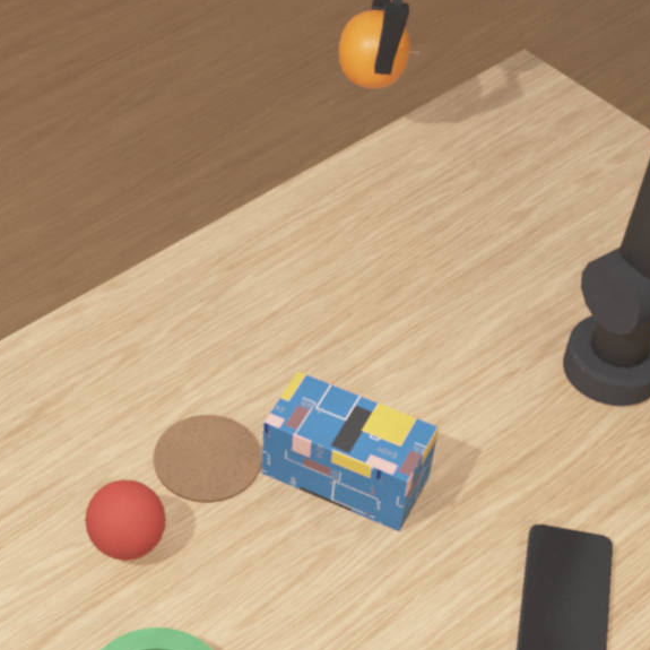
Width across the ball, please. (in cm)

6.4 cm

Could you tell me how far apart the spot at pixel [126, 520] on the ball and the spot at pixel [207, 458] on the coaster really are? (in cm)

13.6 cm

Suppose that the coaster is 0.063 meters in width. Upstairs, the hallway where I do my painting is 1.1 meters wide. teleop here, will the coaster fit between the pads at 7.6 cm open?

Yes

